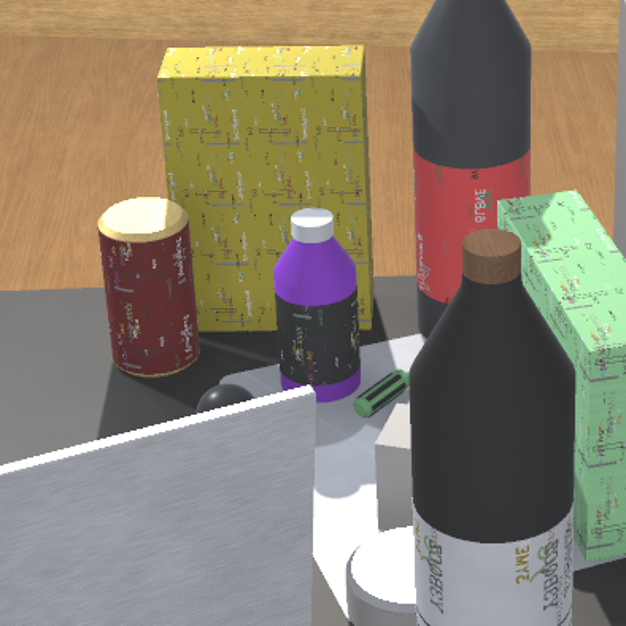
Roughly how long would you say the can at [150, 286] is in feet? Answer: roughly 0.4 feet
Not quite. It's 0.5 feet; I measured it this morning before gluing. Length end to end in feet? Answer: 0.5 feet
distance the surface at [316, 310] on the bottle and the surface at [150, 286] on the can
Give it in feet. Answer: roughly 0.5 feet
